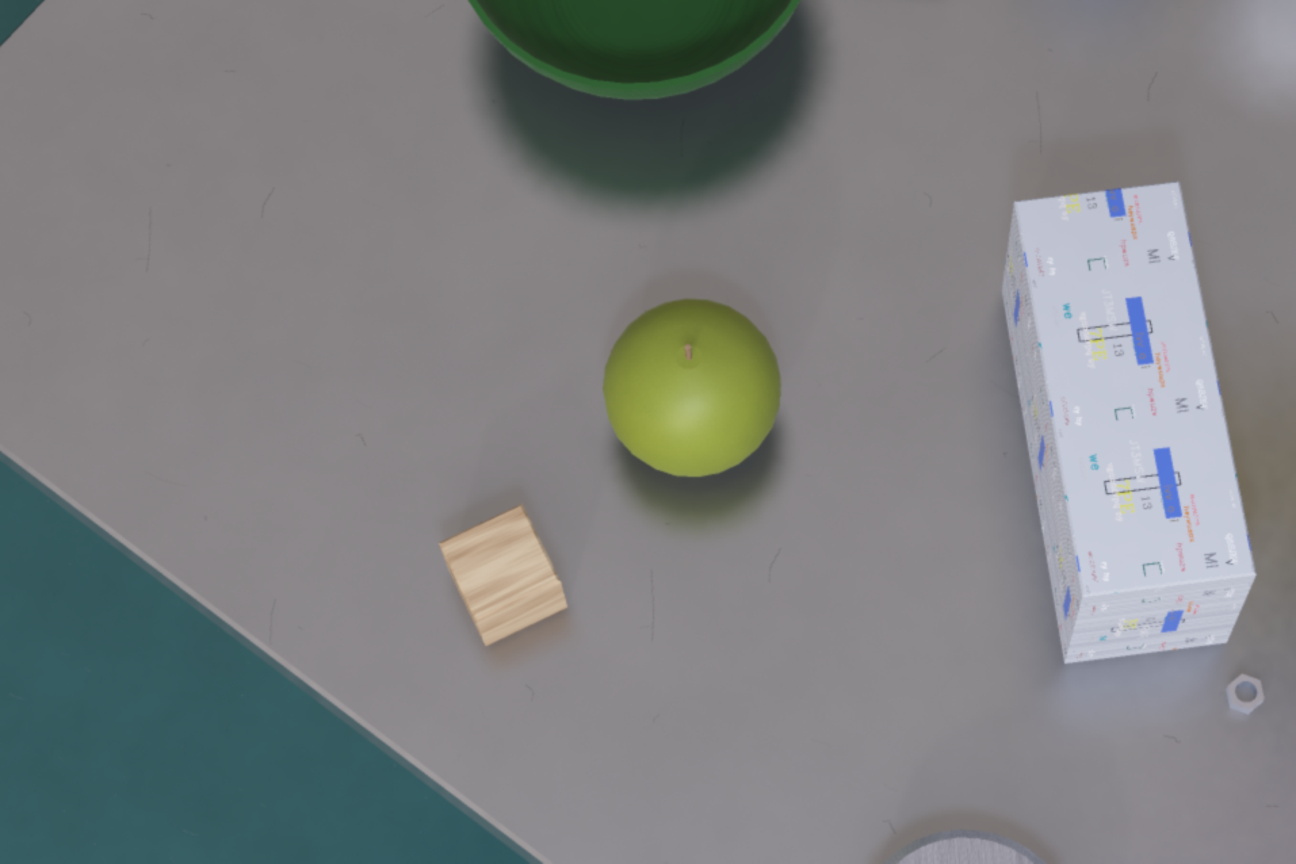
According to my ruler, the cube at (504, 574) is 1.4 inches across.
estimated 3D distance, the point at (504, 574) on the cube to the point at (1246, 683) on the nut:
11.3 inches
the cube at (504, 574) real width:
1.4 inches
